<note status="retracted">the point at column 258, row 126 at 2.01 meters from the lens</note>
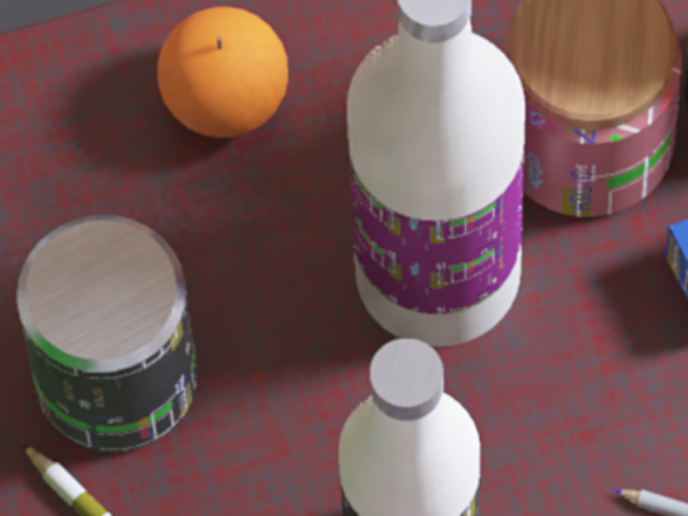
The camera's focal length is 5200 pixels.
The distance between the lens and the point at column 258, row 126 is 2.41 meters.
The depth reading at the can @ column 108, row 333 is 2.27 meters.
